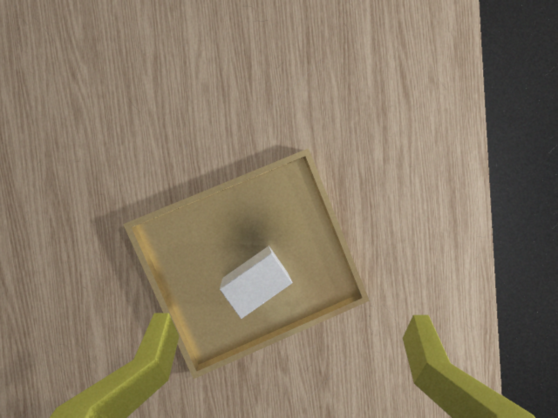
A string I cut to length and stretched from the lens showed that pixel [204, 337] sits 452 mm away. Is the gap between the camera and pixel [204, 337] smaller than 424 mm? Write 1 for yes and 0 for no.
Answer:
0
